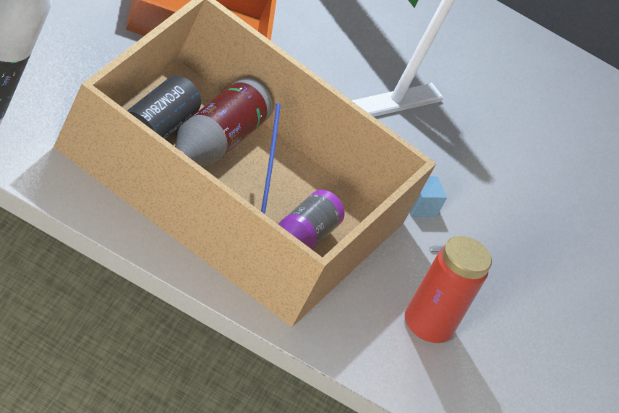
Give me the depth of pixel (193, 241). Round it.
4.5 m
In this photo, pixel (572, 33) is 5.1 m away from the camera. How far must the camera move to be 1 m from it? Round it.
4.1 m
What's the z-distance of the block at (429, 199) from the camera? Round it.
4.7 m
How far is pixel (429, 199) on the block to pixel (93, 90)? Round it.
0.5 m
